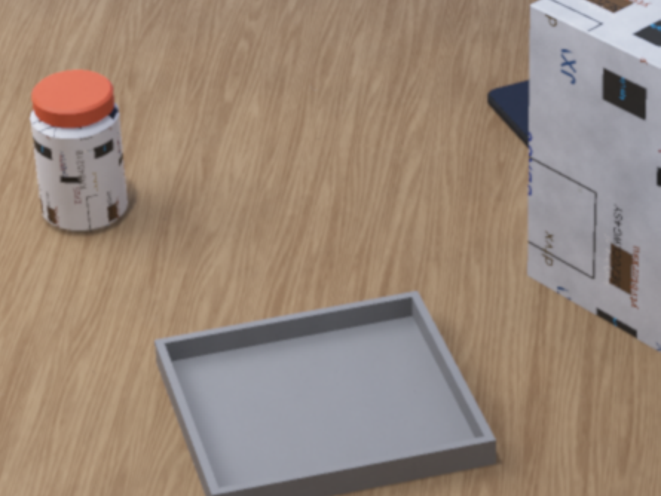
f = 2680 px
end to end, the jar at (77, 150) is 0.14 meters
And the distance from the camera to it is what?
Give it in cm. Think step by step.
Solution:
True span ≈ 14.0 cm (from the question)
Endpoints: (70, 70), (86, 231)
Apparent span = sqrt((86 - 70)^2 + (231 - 70)^2) = 162 px
Distance = focal length * true span / apparent span = 2680 * 14.0 / 162 = 231.6 cm
